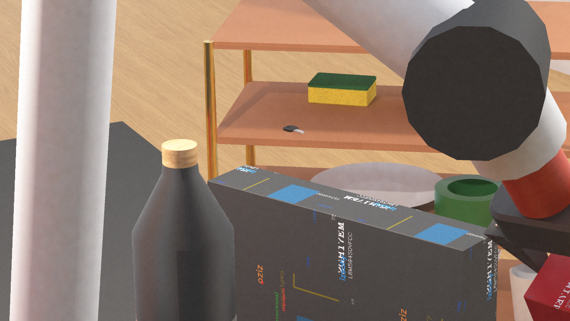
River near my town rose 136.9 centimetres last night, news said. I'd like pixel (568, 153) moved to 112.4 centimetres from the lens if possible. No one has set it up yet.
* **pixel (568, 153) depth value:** 244.8 centimetres
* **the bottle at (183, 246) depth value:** 144.7 centimetres
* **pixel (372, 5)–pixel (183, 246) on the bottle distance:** 37.8 centimetres
